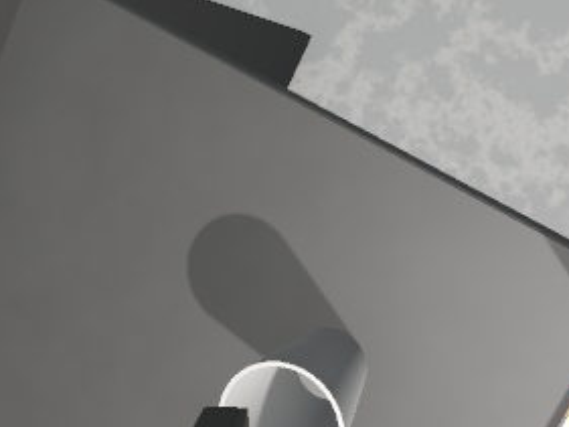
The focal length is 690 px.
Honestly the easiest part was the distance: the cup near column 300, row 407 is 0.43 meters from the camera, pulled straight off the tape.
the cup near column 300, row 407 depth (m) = 0.43
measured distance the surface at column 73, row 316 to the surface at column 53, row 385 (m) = 0.06
